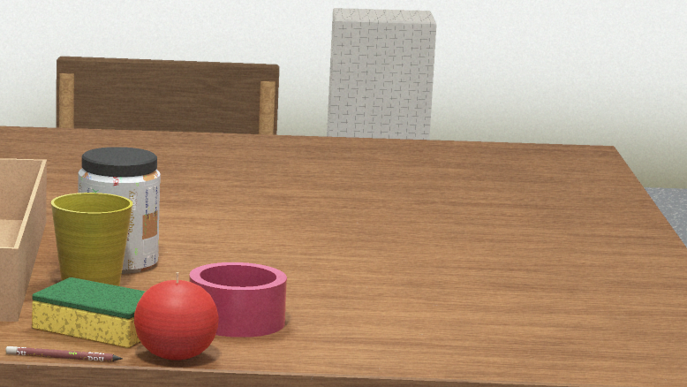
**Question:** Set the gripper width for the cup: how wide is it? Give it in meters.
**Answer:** 0.07

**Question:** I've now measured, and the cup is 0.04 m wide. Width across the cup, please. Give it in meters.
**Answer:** 0.04

